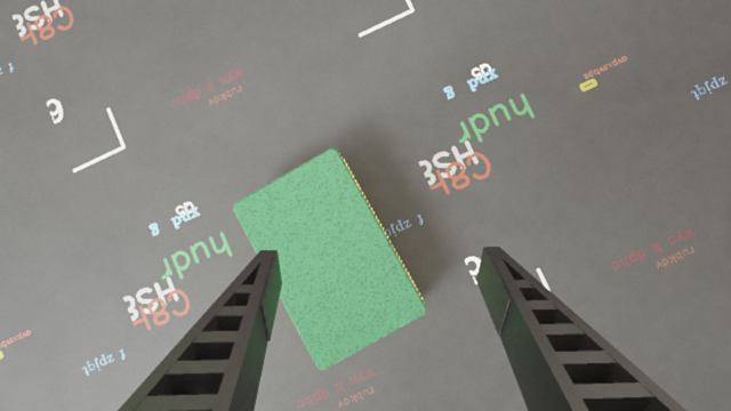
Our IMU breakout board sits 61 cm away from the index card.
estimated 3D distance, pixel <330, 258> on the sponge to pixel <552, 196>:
13.1 cm
